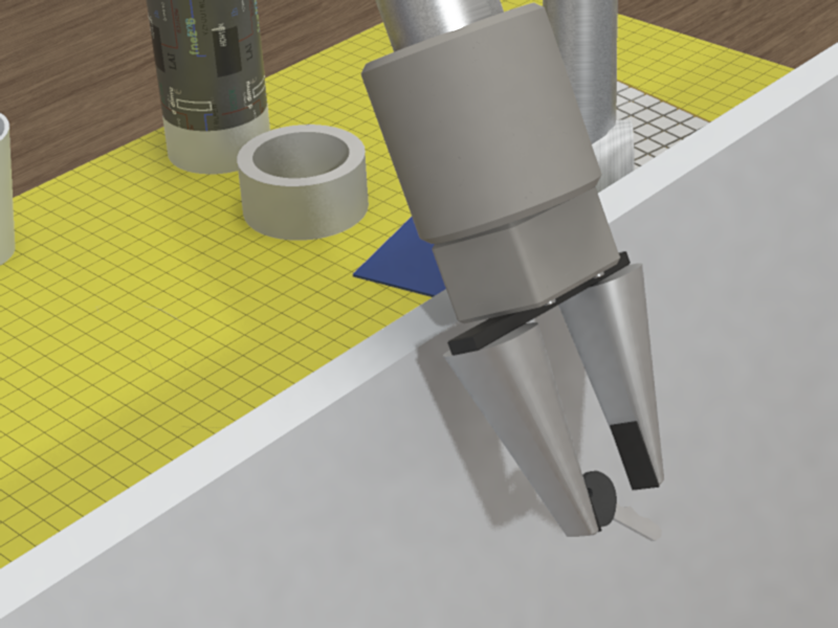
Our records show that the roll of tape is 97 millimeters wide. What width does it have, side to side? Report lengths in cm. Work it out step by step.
True span = 9.7 cm (from the question)
Answer: 9.7 cm
